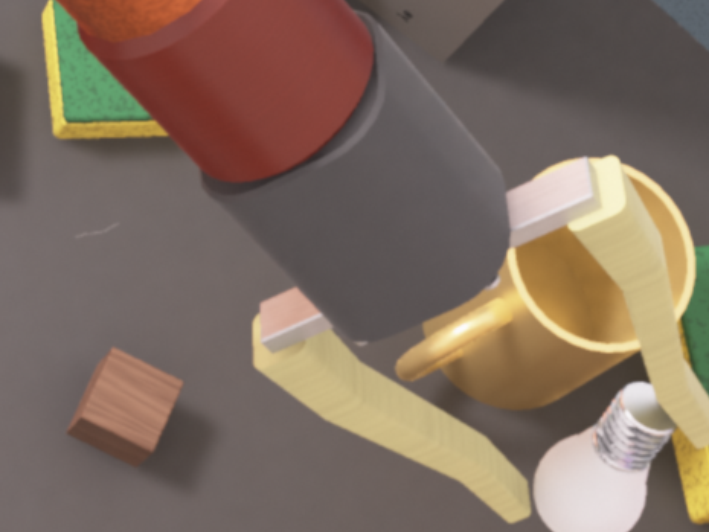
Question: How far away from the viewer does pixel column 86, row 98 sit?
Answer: 1043 millimeters

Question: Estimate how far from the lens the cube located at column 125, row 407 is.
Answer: 1008 millimeters

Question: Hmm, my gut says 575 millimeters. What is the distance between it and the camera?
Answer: 1008 millimeters

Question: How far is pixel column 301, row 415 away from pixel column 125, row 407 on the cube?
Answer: 86 millimeters

